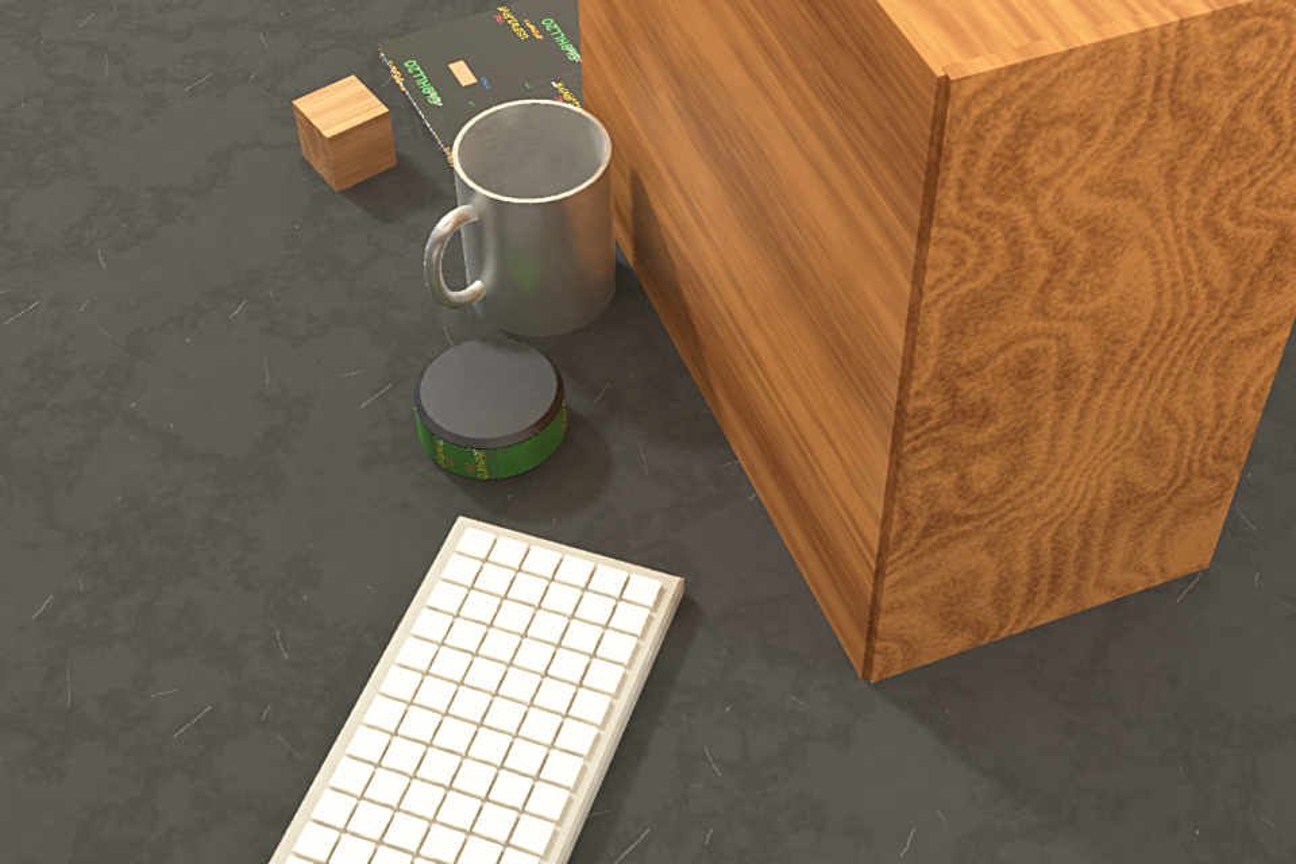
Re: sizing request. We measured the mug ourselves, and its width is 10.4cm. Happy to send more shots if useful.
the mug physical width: 10.4cm
